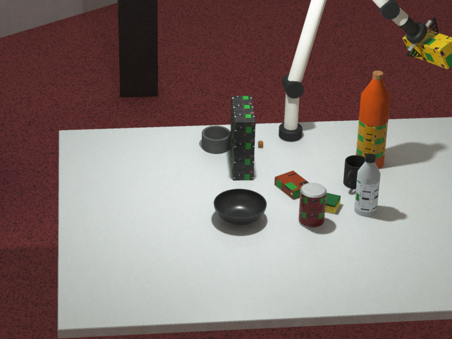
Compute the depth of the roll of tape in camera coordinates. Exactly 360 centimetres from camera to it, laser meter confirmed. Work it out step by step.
Depth = 360.0 cm (your figure)
There's nothing to calculate: the depth is 360.0 cm.
